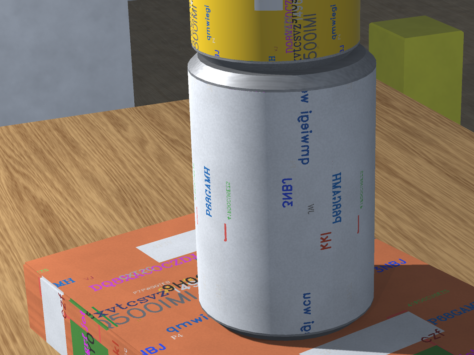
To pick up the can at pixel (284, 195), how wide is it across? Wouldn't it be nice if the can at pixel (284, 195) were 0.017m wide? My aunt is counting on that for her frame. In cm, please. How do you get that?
Distance: about 47.7 cm
Edges: (193, 198), (374, 189)
Apparent size = sqrt((374 - 193)^2 + (198 - 189)^2) = 181 px
Focal length: about 1200 px
Actual size = distance * apparent size / focal length = 47.7 * 181 / 1200 = 7.2 cm
